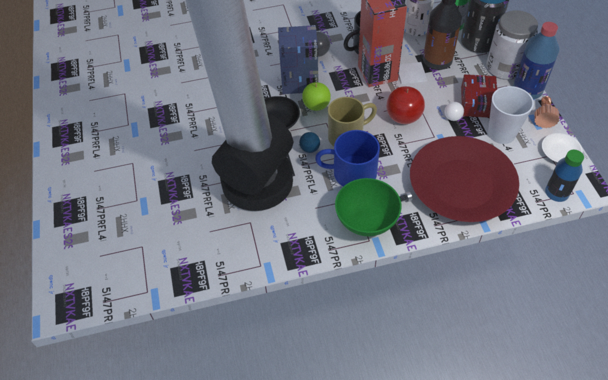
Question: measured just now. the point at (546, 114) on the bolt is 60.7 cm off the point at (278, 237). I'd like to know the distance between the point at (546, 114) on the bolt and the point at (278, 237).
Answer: 60.7 cm.

